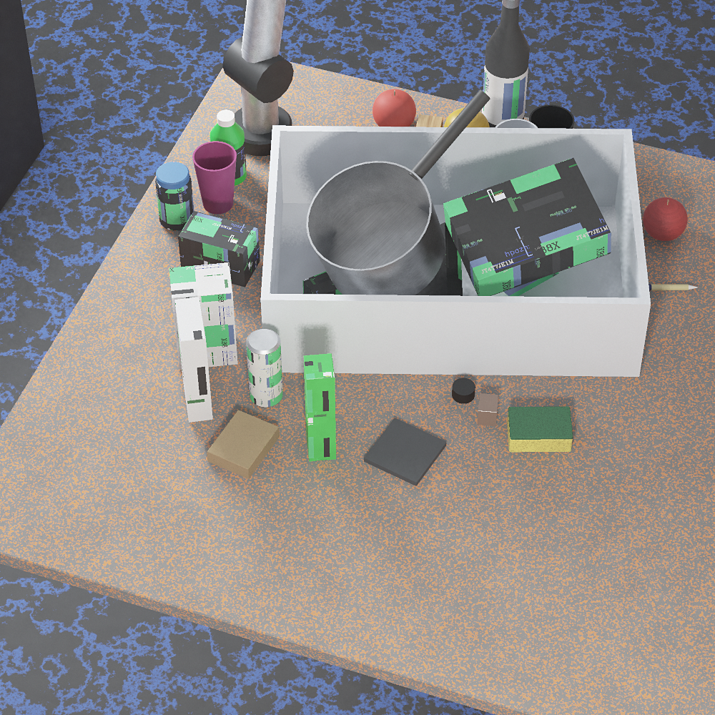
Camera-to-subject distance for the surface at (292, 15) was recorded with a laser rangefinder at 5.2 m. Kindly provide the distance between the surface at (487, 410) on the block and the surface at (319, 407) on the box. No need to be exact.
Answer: 0.3 m.
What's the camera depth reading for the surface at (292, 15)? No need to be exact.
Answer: 5.2 m.
